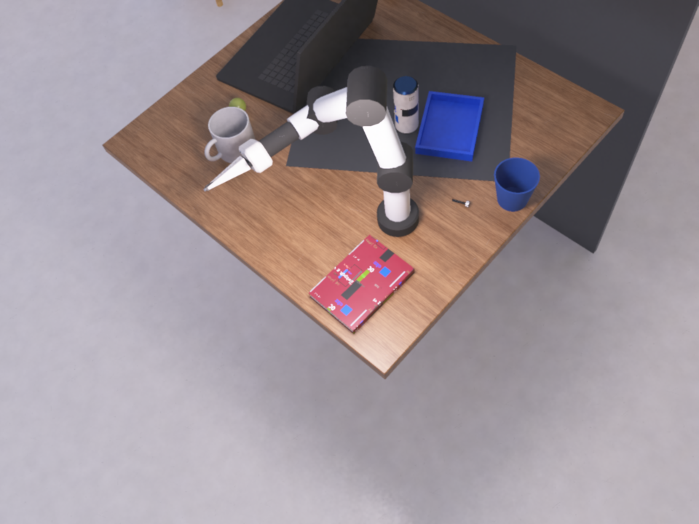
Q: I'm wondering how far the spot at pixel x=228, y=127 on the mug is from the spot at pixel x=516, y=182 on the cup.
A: roughly 0.66 m
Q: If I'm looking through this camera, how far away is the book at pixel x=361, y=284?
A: roughly 1.42 m
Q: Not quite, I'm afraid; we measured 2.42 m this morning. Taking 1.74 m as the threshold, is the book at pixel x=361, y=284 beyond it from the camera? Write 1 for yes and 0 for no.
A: 1
